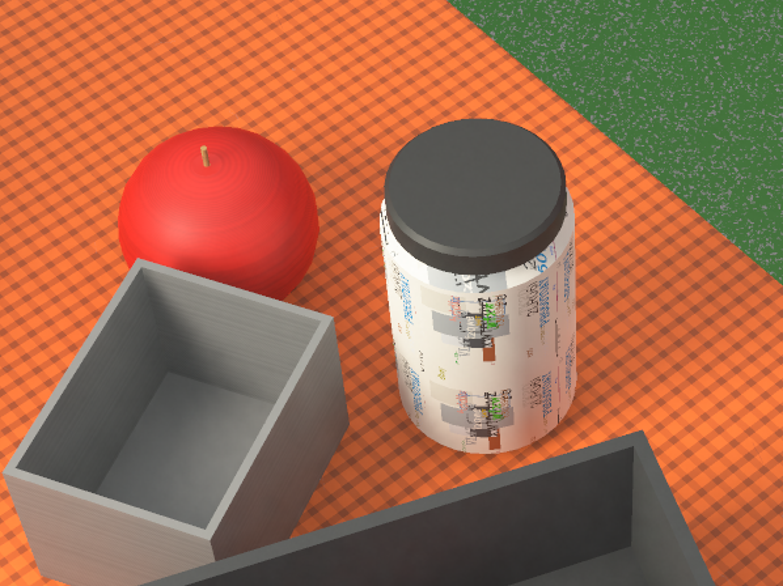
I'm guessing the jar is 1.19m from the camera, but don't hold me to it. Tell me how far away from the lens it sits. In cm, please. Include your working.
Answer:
True size ≈ 7.2 cm
Edges: (387, 287), (575, 284)
Apparent size = √((575 - 387)² + (287 - 284)²) = 188 px
Focal length ≈ 2280 px
Depth = focal length × true size / apparent size = 2280 × 7.2 / 188 = 87.3 cm
